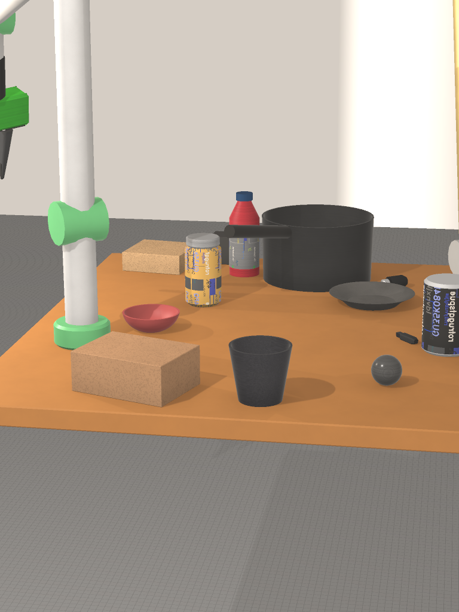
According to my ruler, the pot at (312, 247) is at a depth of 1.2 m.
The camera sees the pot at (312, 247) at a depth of 1.2 m.
